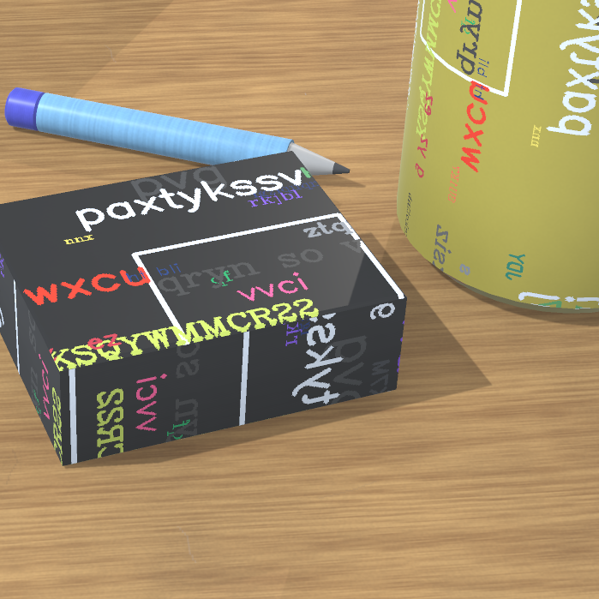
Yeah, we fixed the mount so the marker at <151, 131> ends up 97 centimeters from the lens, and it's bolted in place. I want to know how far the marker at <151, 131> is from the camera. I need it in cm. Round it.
97 centimeters from the camera.
